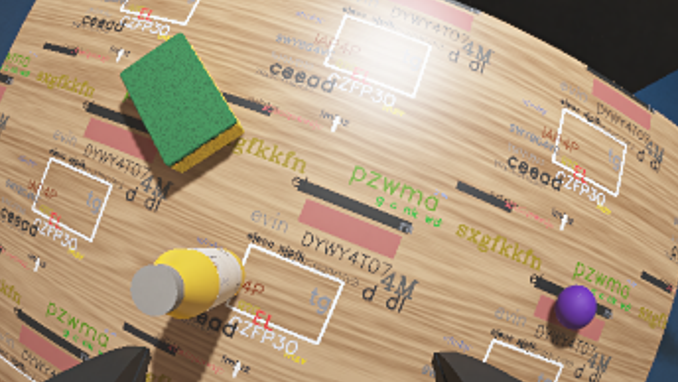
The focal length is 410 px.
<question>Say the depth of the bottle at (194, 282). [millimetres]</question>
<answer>240</answer>
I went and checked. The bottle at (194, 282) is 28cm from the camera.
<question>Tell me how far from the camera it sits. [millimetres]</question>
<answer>280</answer>
